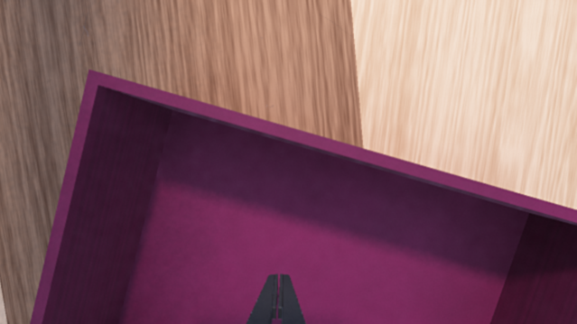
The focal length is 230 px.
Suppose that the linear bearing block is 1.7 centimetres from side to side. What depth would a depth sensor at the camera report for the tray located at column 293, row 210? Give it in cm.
That's 12 centimetres.

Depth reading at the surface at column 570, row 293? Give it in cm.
9.5 centimetres, roughly.

